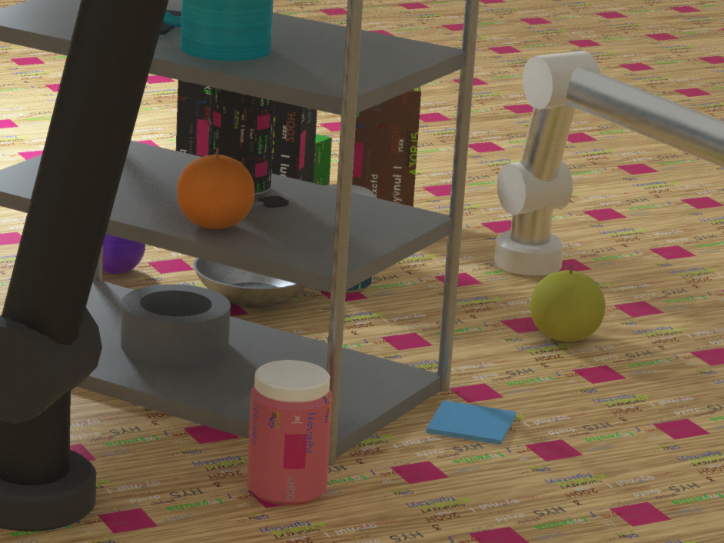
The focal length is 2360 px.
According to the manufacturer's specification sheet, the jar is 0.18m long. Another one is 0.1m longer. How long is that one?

0.28m.

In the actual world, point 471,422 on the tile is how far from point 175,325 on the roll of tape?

0.43m.

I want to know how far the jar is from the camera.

2.9m.

